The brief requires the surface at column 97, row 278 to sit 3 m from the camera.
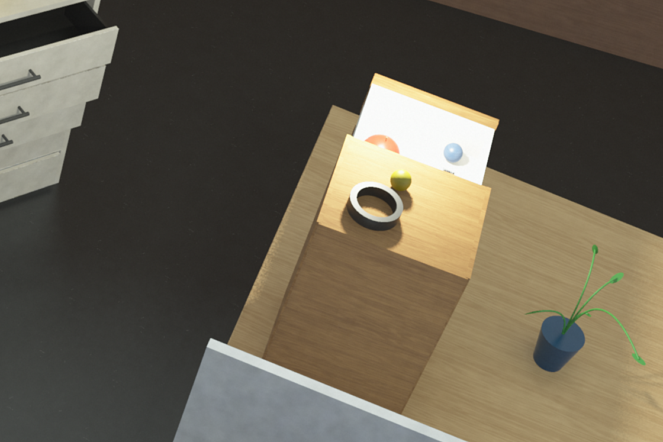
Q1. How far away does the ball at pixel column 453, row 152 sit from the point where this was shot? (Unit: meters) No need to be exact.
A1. Maybe 3.2 m.

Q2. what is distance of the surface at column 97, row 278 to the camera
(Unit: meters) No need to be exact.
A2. It's roughly 4.4 m from the lens.

